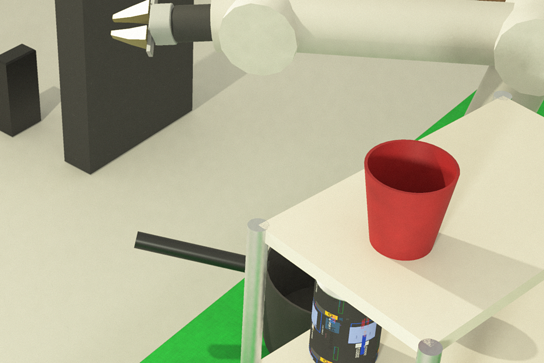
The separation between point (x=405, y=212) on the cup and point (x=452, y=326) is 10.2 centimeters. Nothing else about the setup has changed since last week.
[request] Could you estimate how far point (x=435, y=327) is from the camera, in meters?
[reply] 0.984 m.
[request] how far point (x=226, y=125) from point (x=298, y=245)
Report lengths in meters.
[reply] It comes to 1.885 m.
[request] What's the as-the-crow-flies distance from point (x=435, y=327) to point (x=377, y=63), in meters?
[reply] I get 2.272 m.
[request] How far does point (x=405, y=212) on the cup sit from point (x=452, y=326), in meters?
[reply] 0.102 m
